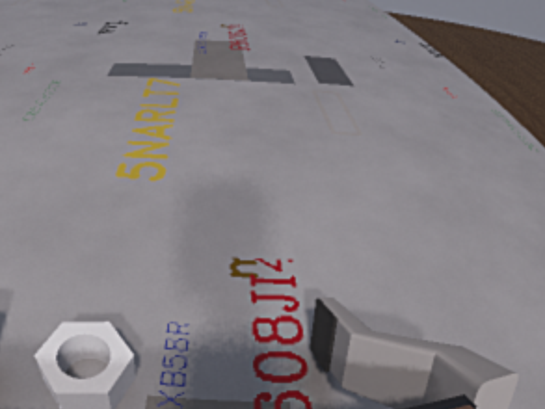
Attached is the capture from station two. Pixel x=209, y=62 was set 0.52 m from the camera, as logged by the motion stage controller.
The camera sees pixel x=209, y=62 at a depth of 0.52 m.
